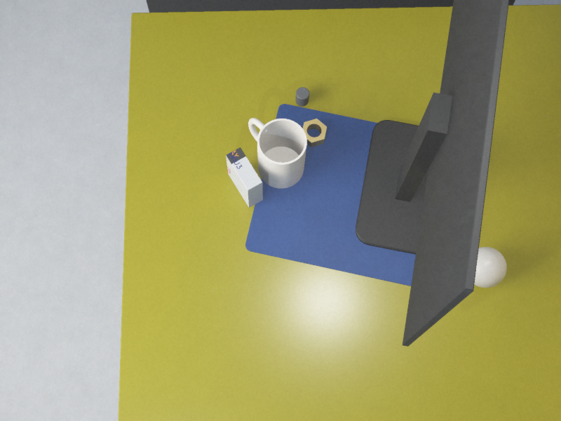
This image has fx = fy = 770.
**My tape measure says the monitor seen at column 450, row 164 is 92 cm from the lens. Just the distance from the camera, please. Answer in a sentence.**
The z-distance from the camera to the monitor seen at column 450, row 164 is 92 cm.

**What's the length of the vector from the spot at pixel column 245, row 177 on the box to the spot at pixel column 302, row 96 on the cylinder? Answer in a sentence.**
As the crow flies, the spot at pixel column 245, row 177 on the box to the spot at pixel column 302, row 96 on the cylinder is 19.7 cm.

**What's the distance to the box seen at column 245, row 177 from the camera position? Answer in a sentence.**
The z-distance from the camera to the box seen at column 245, row 177 is 117.2 cm.

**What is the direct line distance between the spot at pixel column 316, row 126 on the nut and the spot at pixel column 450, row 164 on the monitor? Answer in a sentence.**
The spot at pixel column 316, row 126 on the nut and the spot at pixel column 450, row 164 on the monitor are 39.6 cm apart.

